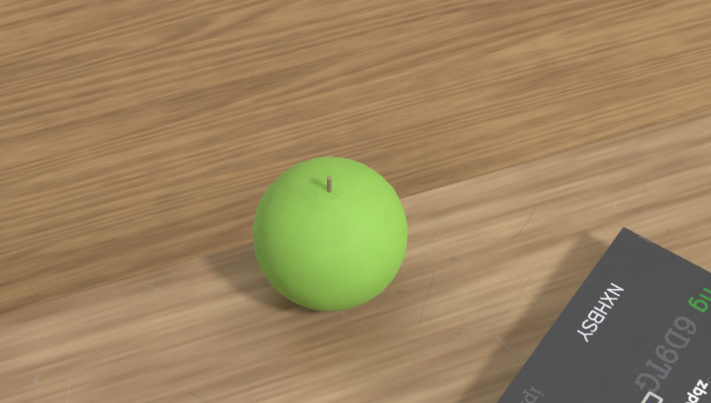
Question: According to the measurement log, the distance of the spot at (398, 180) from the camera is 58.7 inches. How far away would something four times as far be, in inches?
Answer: 234.8

